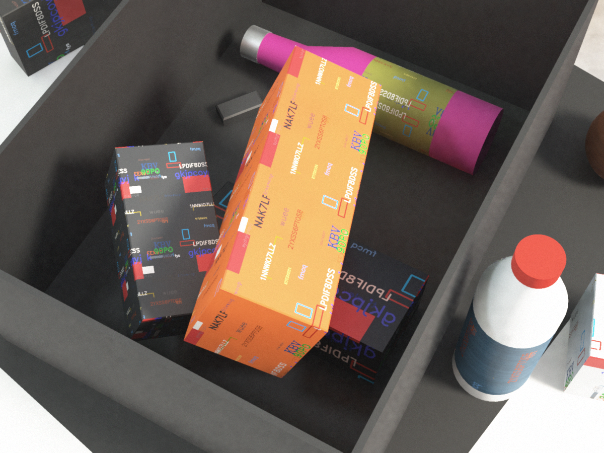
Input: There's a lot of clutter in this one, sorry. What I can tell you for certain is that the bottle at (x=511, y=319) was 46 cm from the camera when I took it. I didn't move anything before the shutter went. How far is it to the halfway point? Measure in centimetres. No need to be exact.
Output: 23 cm
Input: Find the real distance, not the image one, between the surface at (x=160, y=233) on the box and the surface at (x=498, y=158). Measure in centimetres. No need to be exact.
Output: 26 cm
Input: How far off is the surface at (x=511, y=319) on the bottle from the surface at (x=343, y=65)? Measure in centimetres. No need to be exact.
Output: 23 cm
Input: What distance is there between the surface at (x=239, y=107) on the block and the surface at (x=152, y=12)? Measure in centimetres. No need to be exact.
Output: 11 cm
